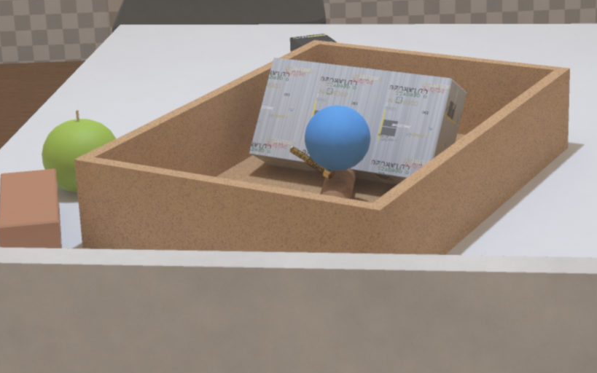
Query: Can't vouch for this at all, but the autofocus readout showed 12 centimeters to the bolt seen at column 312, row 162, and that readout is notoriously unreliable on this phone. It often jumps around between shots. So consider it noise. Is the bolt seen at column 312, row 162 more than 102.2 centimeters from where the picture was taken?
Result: yes
